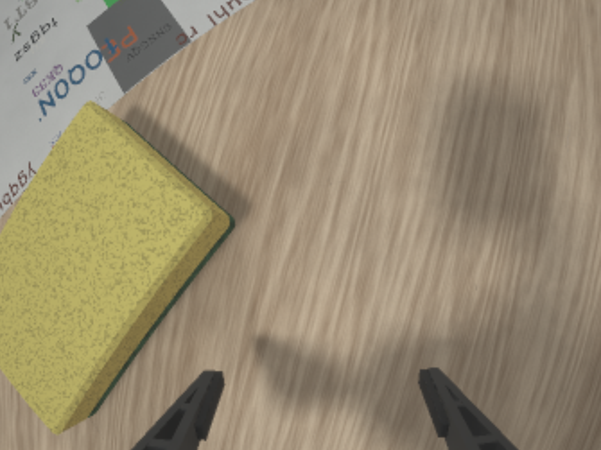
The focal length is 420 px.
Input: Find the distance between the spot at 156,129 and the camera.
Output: 15.8 cm
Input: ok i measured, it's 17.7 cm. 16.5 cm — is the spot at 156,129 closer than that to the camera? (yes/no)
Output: no
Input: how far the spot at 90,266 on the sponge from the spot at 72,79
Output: 10.8 cm
